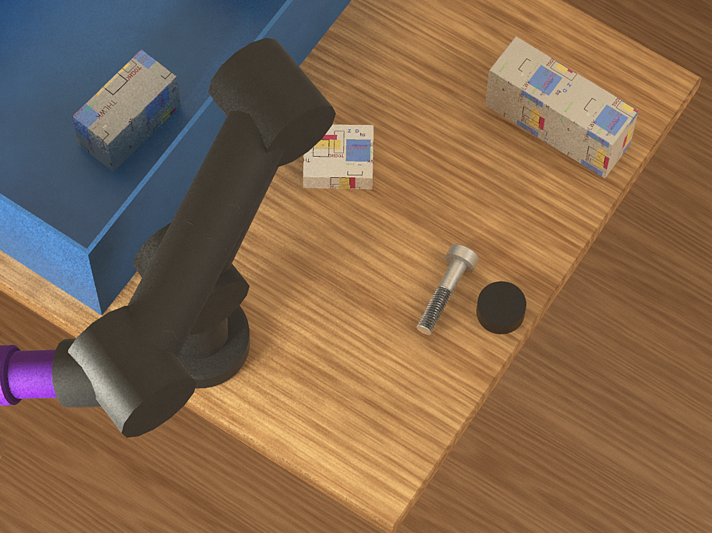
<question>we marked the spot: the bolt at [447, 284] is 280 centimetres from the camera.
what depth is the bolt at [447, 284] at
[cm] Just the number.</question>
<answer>280</answer>
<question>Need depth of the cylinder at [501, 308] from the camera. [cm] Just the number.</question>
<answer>279</answer>
